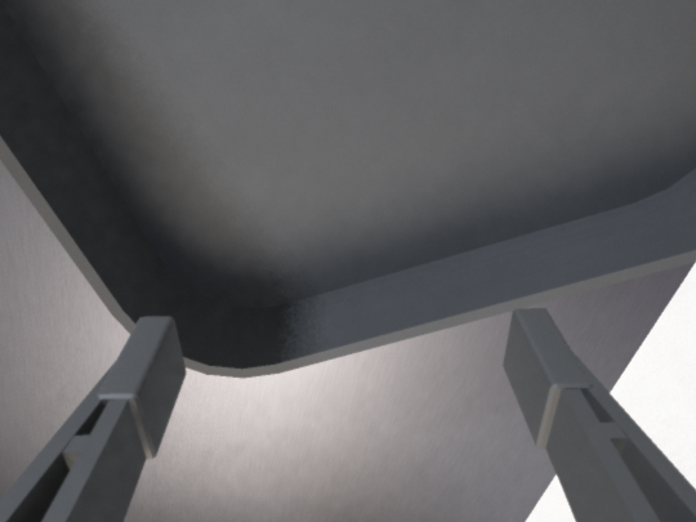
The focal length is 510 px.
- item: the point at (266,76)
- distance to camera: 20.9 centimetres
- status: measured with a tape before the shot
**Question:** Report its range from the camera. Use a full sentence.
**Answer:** Measured from the camera, the point at (266,76) is 20.9 centimetres away.

